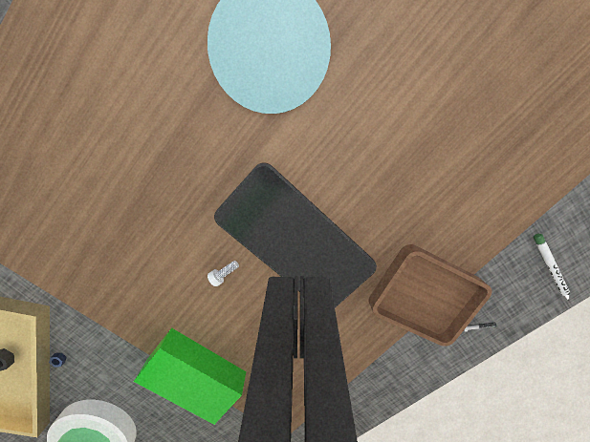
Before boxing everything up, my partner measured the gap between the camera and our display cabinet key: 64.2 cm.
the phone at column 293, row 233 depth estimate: 28.3 cm
